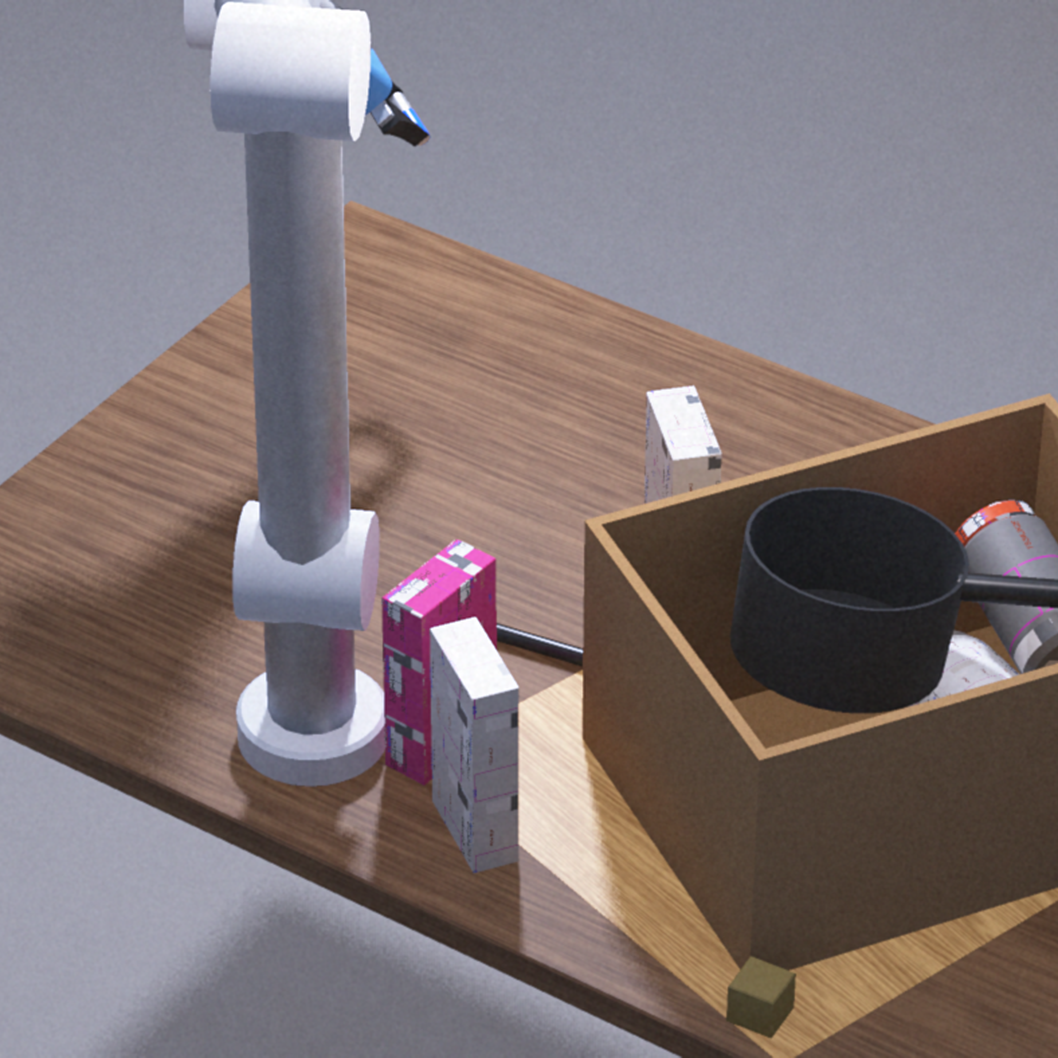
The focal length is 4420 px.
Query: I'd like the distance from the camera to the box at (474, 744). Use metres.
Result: around 3.29 m
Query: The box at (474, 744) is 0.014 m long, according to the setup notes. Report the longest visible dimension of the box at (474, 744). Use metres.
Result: That 0.014 m doesn't fit this picture. I'd estimate 0.2 m.
